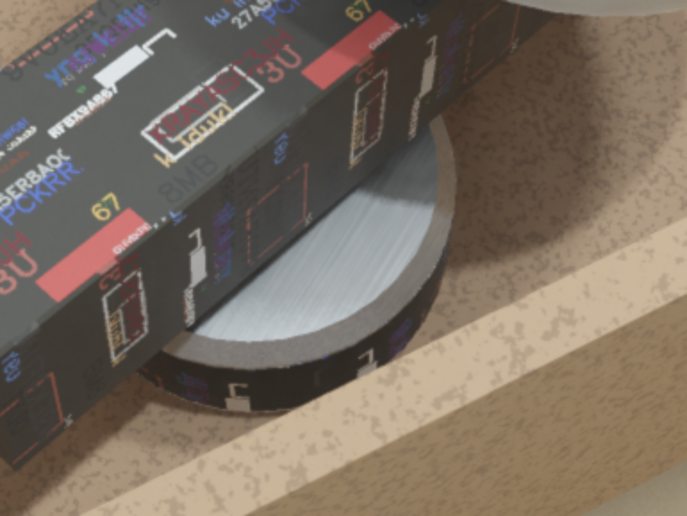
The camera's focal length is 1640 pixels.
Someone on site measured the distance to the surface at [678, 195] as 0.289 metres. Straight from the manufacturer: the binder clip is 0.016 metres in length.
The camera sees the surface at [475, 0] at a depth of 0.245 metres.
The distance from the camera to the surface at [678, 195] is 0.289 metres.
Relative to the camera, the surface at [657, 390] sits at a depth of 0.217 metres.
